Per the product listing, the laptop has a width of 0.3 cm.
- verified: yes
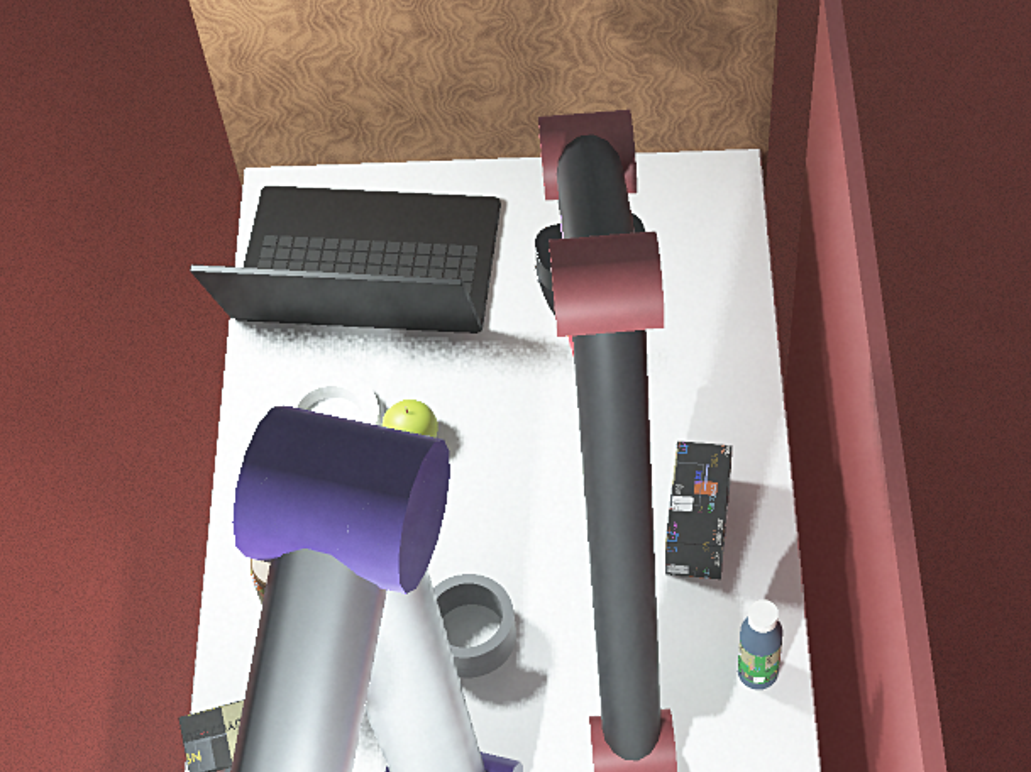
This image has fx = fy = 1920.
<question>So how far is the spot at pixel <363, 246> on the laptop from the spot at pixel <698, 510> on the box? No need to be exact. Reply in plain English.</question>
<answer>The distance is about 0.6 m.</answer>
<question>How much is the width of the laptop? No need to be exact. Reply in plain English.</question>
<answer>Roughly 0.3 m. The 0.3 cm figure must have the wrong number or unit.</answer>
